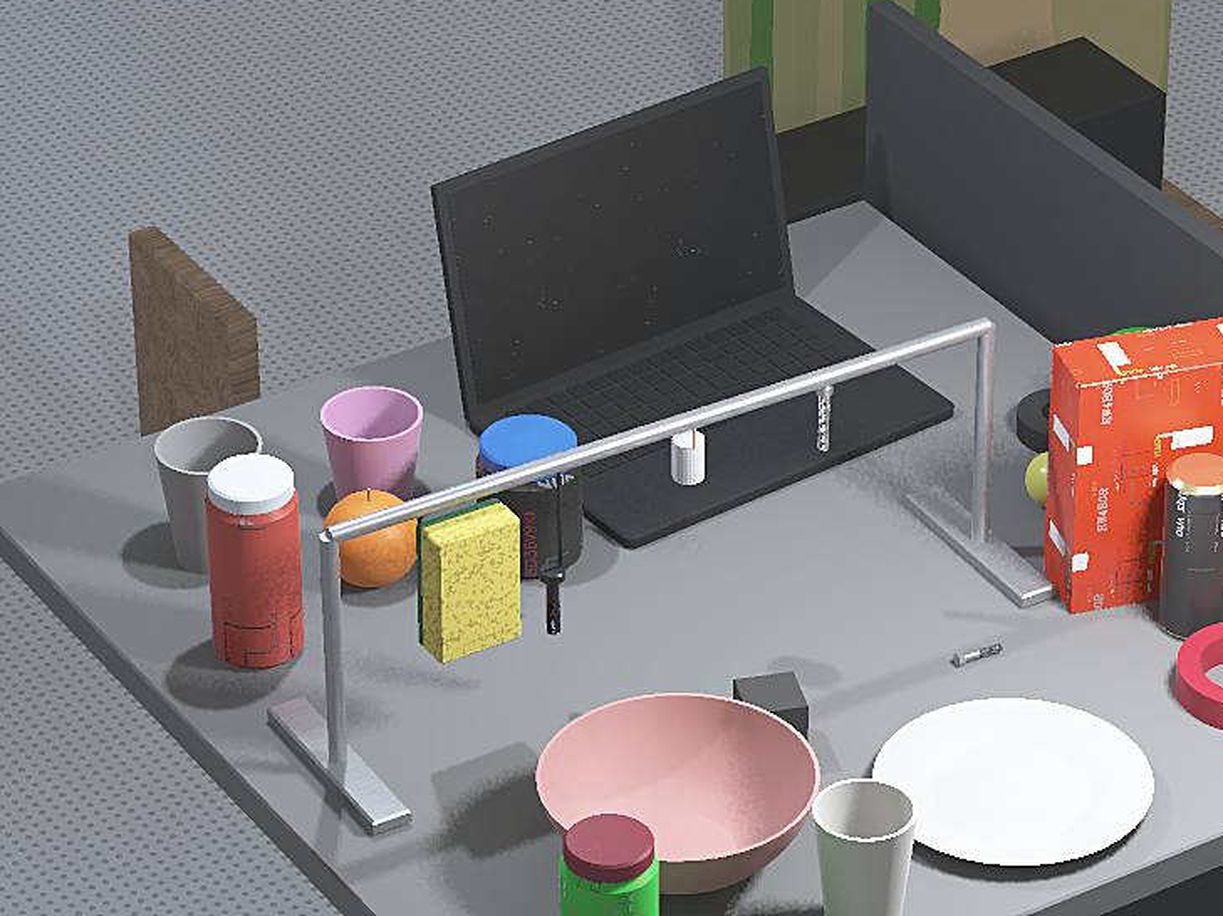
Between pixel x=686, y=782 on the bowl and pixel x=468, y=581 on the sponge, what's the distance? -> 0.21m.
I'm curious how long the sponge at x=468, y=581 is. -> 0.11m.
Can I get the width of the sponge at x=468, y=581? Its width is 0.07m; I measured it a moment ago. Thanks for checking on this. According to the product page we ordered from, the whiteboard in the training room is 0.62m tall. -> 0.07m.
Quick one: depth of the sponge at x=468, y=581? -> 3.74m.
